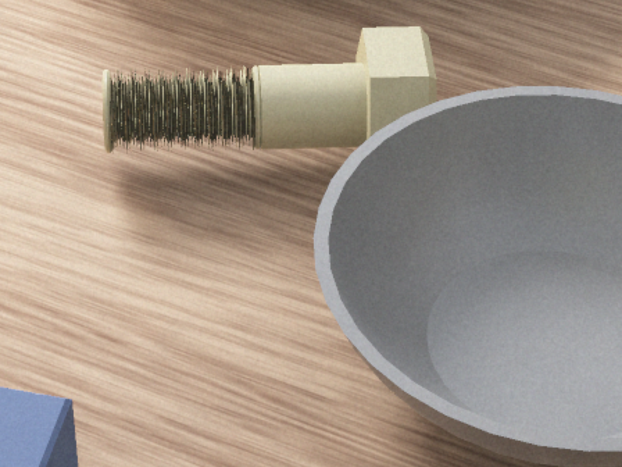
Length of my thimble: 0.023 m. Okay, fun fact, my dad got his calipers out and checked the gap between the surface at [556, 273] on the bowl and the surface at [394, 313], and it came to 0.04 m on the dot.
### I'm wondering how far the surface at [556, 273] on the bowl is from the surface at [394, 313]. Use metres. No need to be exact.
0.04 m

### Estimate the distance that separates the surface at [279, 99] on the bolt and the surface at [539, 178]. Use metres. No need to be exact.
0.06 m

